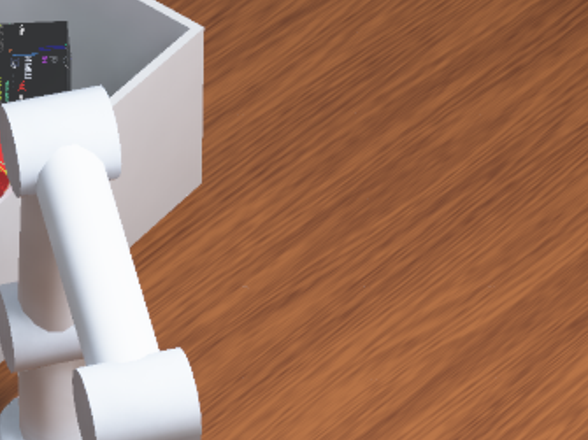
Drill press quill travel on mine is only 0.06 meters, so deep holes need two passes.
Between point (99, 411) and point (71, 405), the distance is 0.47 meters.
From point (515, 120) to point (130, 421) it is 0.99 meters.
